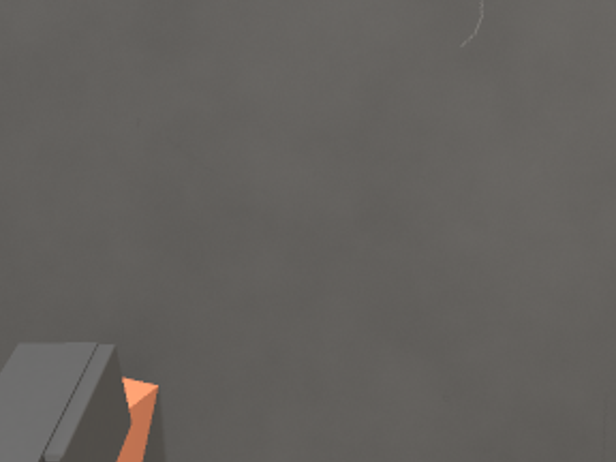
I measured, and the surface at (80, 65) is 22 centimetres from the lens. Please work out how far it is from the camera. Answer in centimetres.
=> 22
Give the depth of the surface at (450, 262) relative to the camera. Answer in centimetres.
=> 20.9
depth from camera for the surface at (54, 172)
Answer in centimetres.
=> 22.3
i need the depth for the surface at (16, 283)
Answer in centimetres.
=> 22.7
